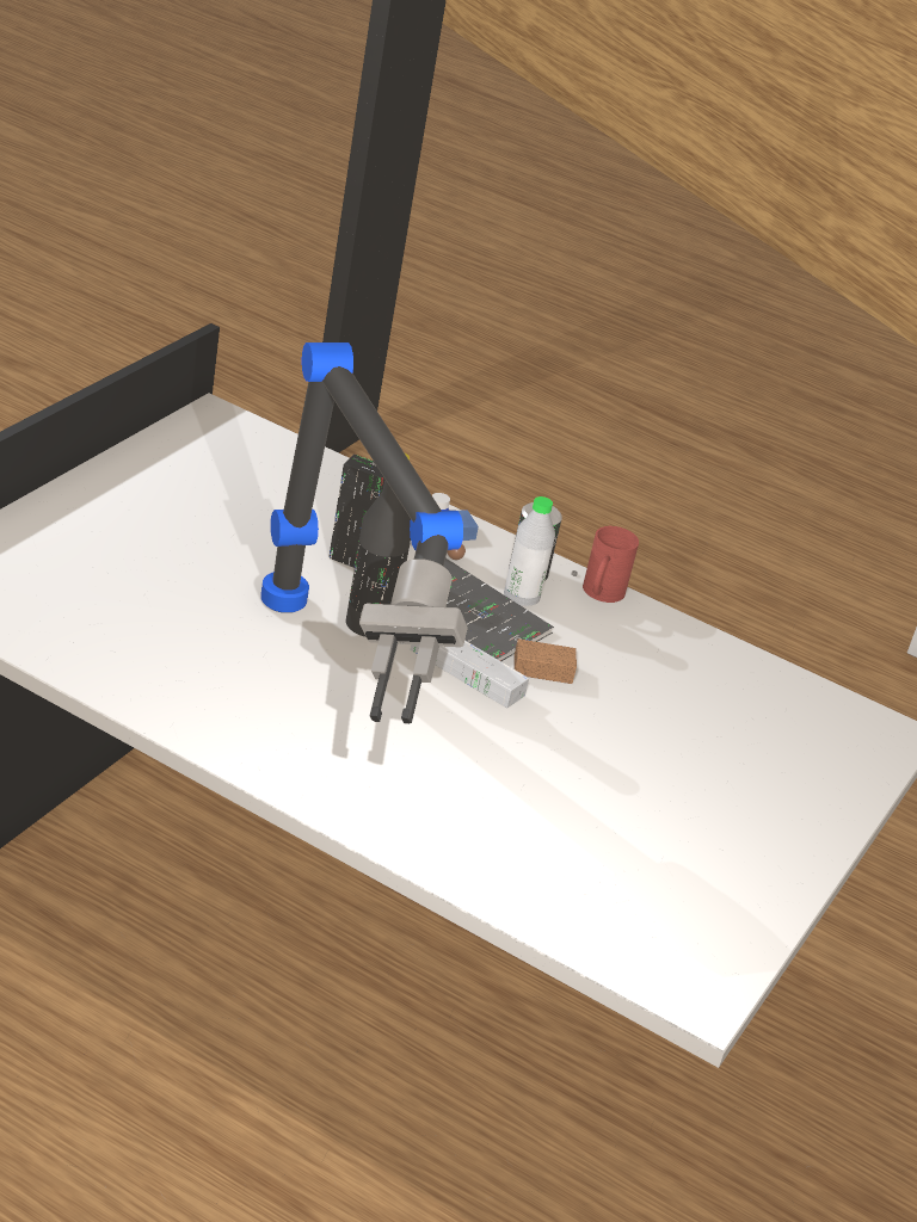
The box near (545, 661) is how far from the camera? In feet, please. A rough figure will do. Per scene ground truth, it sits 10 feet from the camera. Measured from the camera, the box near (545, 661) is 10 feet away.
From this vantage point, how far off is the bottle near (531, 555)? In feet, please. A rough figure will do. The range from the camera to the bottle near (531, 555) is 10 feet.
